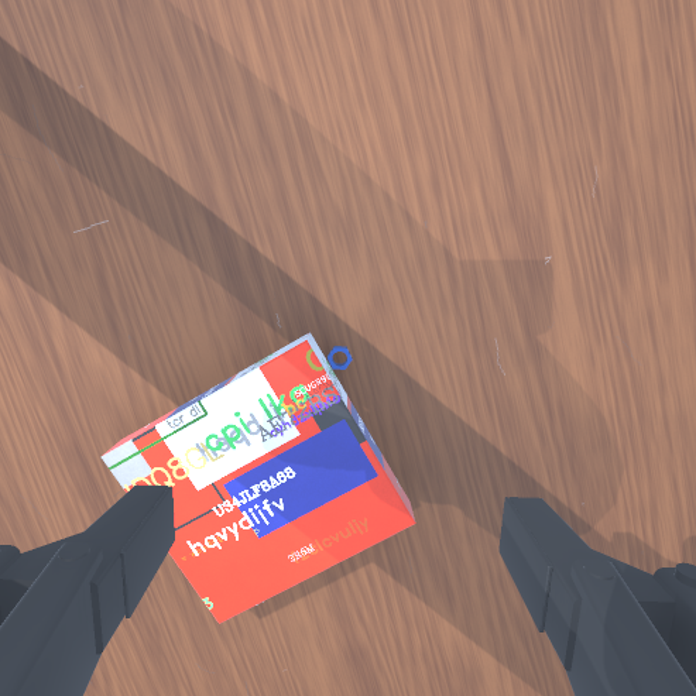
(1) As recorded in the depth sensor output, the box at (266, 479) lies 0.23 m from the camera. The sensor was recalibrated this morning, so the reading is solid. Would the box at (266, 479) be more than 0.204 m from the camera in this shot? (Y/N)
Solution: Y
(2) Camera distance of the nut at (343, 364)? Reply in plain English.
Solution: The camera is 0.24 m from the nut at (343, 364).
